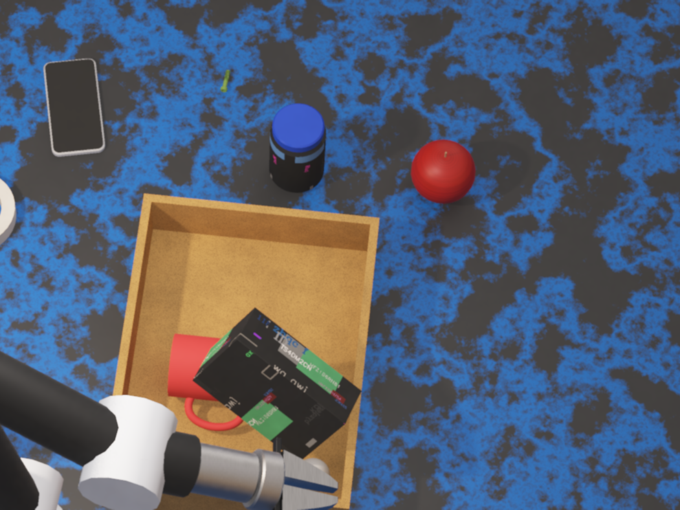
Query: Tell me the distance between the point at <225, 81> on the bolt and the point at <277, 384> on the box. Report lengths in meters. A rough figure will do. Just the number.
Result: 0.5
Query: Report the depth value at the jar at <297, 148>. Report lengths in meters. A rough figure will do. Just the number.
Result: 3.3
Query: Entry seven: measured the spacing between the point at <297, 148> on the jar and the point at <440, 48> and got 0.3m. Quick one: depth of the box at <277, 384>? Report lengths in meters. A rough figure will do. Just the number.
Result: 2.9
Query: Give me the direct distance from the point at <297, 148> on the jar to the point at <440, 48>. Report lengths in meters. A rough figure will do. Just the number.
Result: 0.3
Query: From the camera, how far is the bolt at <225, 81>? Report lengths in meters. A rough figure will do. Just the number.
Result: 3.2
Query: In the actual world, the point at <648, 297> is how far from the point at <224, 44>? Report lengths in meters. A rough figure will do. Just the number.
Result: 0.6
